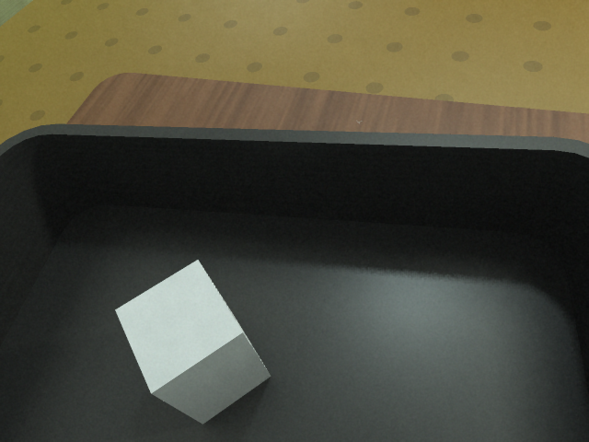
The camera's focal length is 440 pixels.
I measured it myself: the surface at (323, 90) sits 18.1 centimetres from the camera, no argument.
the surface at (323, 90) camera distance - 18.1 centimetres.
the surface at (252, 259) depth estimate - 13.7 centimetres.
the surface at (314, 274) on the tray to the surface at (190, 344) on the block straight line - 5.1 centimetres.
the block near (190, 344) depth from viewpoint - 8.9 centimetres.
